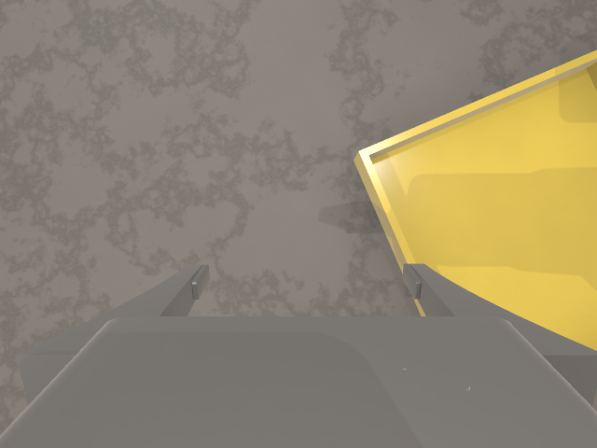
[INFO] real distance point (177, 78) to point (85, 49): 7 cm.
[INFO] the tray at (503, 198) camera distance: 24 cm.
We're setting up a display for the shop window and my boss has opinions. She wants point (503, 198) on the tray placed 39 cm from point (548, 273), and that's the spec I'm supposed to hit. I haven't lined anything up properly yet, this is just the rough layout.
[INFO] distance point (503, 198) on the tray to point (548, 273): 6 cm.
